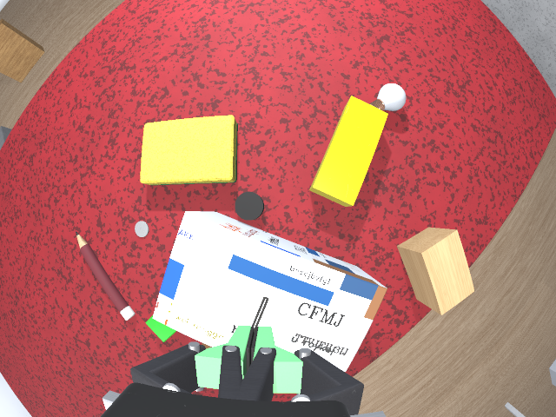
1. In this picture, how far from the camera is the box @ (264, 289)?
~0.179 meters
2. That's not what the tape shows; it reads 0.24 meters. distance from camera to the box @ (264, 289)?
0.24 meters
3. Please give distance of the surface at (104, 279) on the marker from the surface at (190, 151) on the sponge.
~0.25 meters
